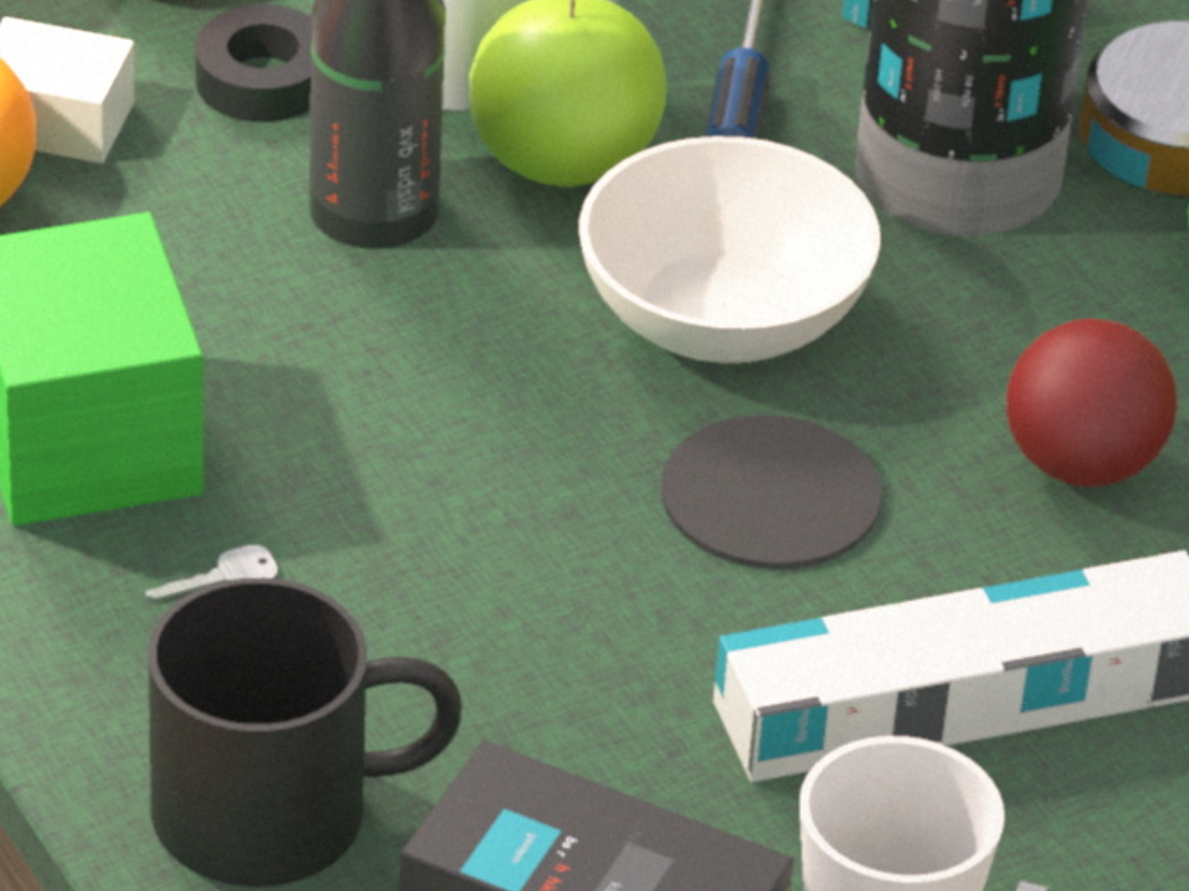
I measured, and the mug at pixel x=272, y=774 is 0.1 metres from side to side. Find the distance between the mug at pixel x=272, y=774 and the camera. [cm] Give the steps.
Real size = 10.0 cm (your figure)
Endpoints: (147, 661), (362, 799)
Apparent size = sqrt((362 - 147)^2 + (799 - 661)^2) = 255 px
Focal length ≈ 5130 px
Distance from the camera = focal length * real size / apparent size = 5130 * 10.0 / 255 = 201.2 cm
